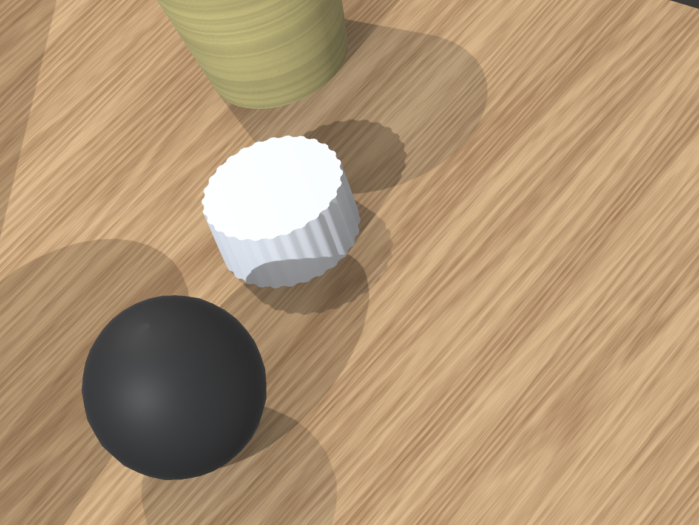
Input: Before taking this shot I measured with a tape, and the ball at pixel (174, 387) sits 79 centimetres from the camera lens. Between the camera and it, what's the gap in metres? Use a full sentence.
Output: The depth of the ball at pixel (174, 387) is 0.79 m.
